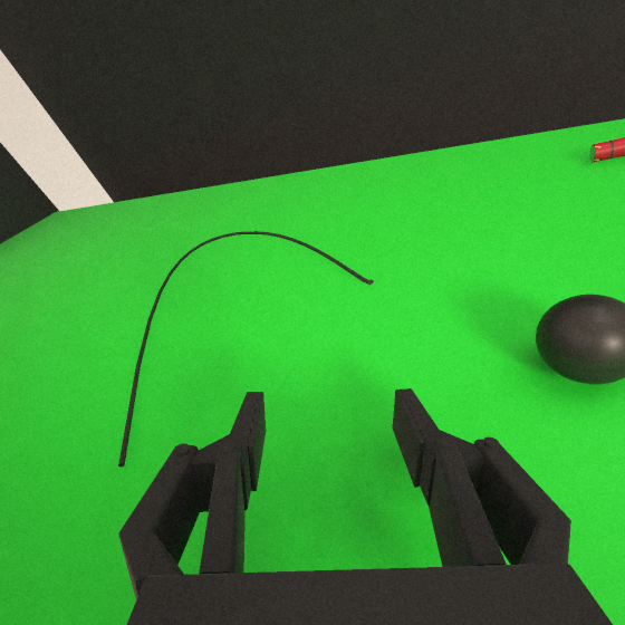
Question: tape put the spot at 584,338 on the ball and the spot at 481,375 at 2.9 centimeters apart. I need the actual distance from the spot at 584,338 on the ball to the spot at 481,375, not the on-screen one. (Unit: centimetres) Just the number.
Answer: 2.9

